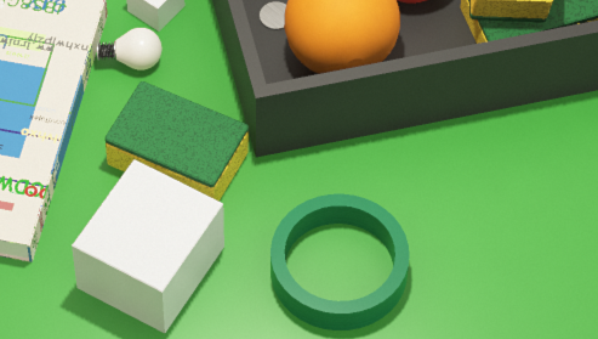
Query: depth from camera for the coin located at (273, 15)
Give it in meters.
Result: 1.8 meters
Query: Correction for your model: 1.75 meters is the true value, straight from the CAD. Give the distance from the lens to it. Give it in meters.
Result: 1.75 meters
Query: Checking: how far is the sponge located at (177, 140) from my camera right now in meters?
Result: 1.66 meters
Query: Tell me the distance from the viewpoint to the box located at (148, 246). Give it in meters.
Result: 1.58 meters
